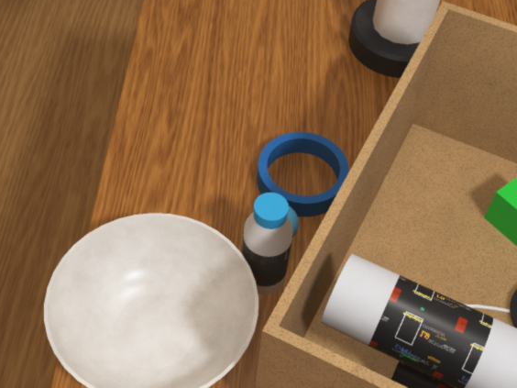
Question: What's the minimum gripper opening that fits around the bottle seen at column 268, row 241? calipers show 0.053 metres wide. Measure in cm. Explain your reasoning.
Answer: Physical size = 5.3 cm (from the question)
So the width is 5.3 cm.
